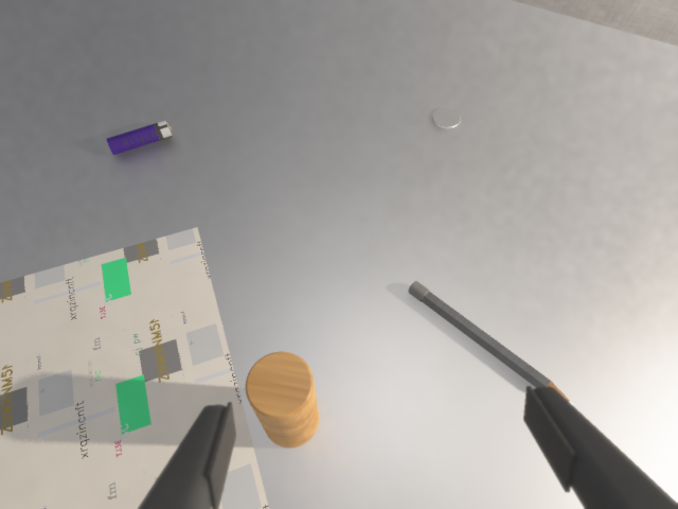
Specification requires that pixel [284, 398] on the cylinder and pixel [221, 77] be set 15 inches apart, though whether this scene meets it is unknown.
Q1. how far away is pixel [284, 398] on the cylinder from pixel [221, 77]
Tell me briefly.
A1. My estimate is 13.4 inches.

